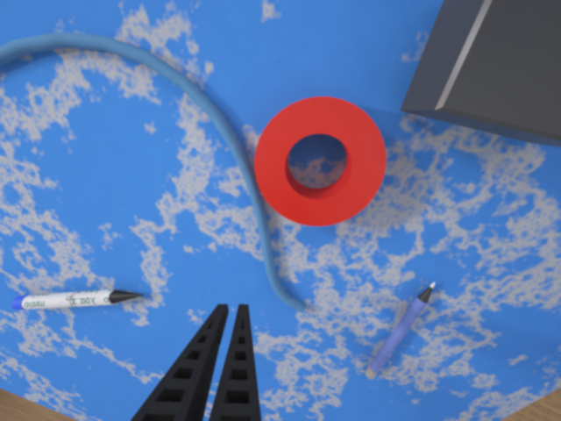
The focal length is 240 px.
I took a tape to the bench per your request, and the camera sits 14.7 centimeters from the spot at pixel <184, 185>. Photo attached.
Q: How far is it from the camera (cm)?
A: 14.7 centimeters
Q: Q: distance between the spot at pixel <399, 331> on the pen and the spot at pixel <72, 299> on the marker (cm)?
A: 24.7 centimeters
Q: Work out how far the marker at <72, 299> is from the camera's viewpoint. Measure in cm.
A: 18.5 centimeters
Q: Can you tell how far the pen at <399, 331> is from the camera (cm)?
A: 16.3 centimeters
